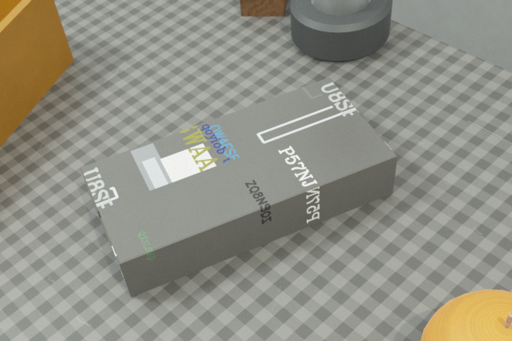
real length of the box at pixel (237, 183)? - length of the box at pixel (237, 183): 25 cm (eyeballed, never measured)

Approximately 18.8 cm.

